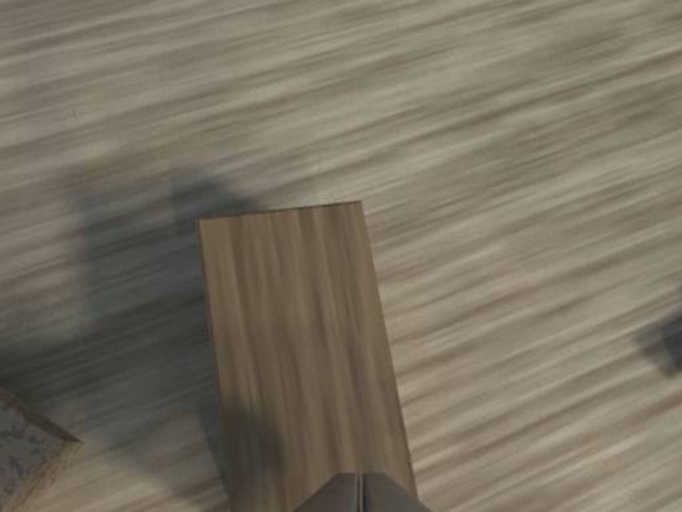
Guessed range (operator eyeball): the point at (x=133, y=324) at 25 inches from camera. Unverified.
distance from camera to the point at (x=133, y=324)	10.4 inches
